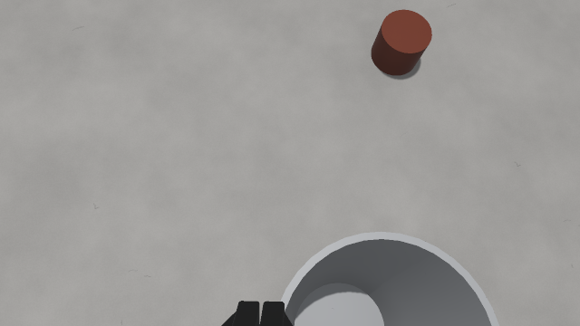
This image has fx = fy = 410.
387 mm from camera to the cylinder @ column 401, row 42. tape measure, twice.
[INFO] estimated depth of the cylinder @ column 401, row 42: 387 mm.
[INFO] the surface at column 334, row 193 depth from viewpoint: 380 mm.
